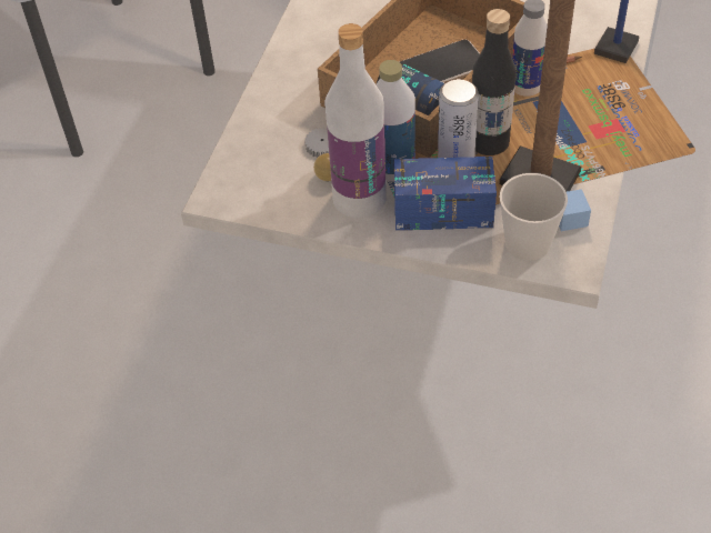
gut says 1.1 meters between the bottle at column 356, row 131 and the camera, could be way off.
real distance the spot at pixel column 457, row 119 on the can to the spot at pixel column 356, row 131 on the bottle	0.17 meters.
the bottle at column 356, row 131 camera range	1.45 meters.
